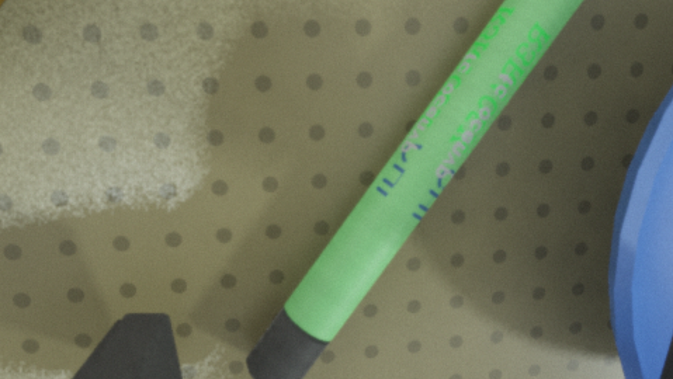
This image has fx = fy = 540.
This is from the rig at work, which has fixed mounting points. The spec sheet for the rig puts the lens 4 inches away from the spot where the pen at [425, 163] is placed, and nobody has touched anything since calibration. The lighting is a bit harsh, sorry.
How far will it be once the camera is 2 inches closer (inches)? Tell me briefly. That comes to 2 inches.
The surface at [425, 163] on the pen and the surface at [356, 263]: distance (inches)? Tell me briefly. I get 1 inch.
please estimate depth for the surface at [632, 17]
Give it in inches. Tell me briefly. Depth: 4 inches.
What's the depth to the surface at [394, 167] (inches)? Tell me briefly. 4 inches.
